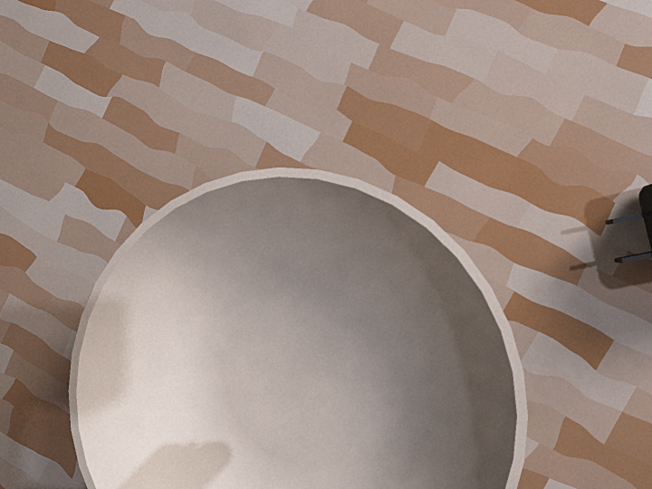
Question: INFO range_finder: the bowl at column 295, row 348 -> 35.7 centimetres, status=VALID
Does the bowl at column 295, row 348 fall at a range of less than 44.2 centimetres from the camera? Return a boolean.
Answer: True

